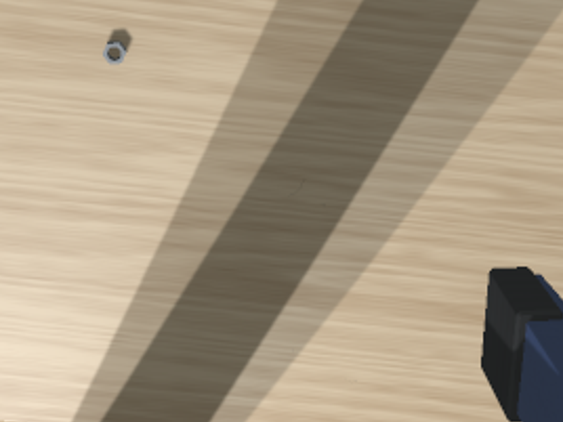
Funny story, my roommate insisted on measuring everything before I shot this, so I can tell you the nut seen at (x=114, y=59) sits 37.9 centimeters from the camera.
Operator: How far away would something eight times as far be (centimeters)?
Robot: 303.2 centimeters.
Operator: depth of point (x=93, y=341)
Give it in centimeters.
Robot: About 44.8 centimeters.
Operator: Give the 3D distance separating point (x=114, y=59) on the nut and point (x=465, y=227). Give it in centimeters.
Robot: About 19.2 centimeters.
